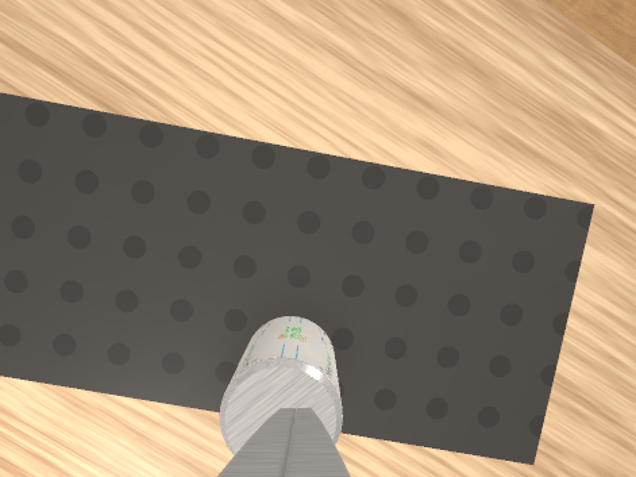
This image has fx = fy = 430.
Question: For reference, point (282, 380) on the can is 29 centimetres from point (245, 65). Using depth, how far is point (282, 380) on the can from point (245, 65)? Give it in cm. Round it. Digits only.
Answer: 29

